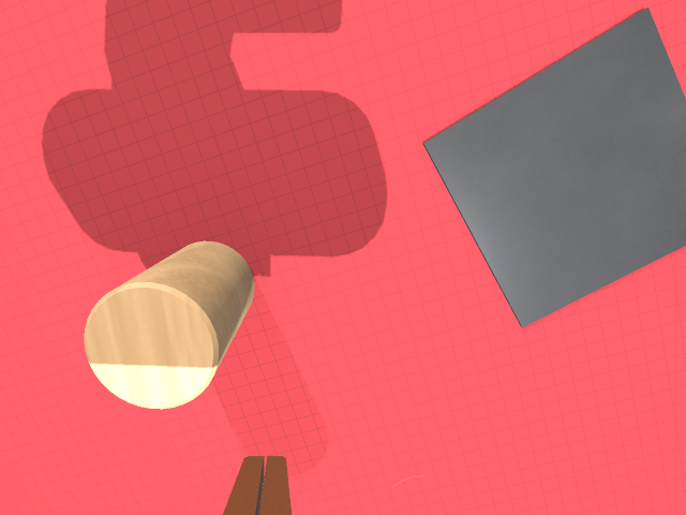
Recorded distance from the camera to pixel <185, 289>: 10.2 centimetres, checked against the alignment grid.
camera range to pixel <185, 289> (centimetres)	10.2
